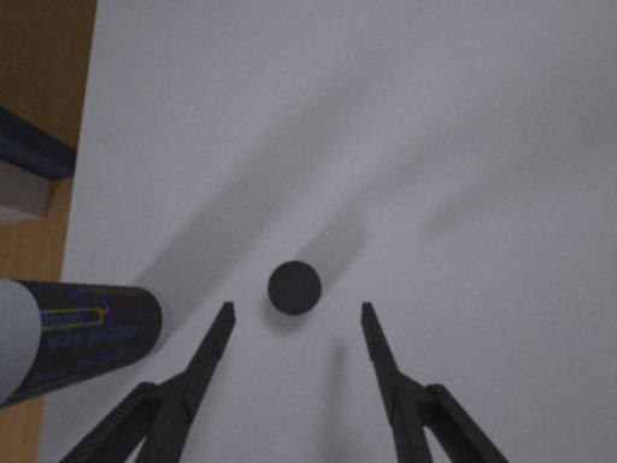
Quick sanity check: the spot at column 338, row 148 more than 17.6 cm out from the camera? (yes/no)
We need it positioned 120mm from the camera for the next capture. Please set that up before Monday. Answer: Yes
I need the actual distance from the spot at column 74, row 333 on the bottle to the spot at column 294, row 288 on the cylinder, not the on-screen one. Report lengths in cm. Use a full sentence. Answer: As the crow flies, the spot at column 74, row 333 on the bottle to the spot at column 294, row 288 on the cylinder is 13.1 cm.
